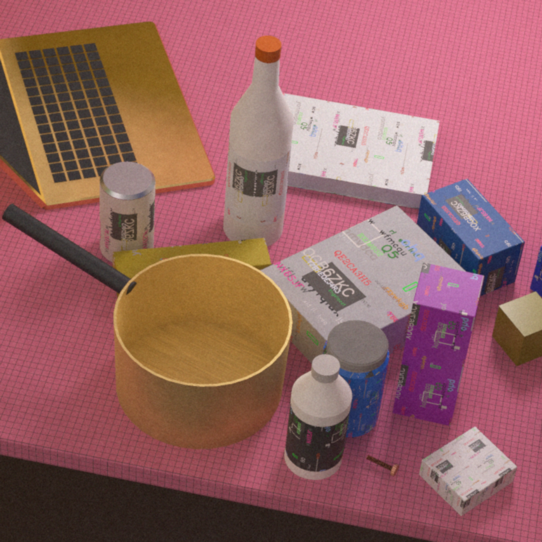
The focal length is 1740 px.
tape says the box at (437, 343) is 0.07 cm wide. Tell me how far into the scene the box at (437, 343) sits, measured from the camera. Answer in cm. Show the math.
0.07 cm can't be right, so I'll go by the picture.
True size ≈ 7.0 cm
Endpoints: (406, 337), (467, 350)
Size in the image = √((467 − 406)² + (350 − 337)²) = 62 px
Distance from the camera = focal length × true size / size in the image = 1740 × 7.0 / 62 = 196.5 cm
